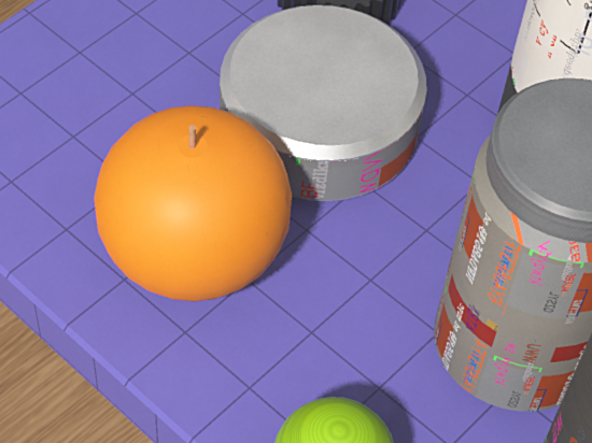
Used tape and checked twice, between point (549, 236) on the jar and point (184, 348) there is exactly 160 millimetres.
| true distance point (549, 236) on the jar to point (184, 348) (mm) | 160 |
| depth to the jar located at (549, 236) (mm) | 434 |
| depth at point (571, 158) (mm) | 433 |
